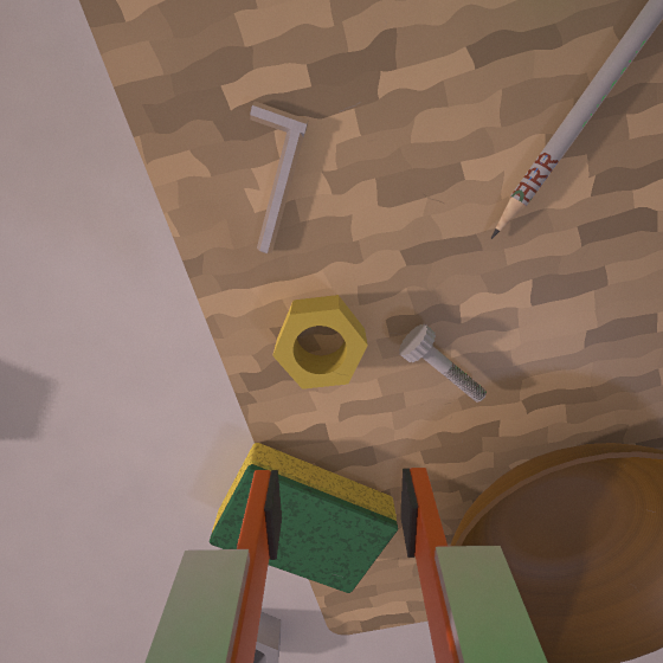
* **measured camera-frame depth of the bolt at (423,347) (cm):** 21.4
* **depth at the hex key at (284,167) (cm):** 19.5
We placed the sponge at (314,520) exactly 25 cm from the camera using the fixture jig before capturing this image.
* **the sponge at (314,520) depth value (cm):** 25
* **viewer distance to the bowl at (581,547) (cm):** 28.7
